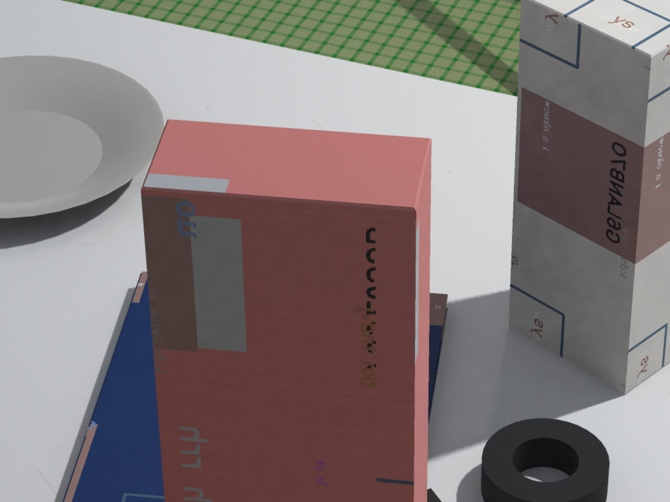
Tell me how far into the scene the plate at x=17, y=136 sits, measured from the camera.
54.4 inches.
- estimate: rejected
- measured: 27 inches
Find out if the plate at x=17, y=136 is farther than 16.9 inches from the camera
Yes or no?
Yes.
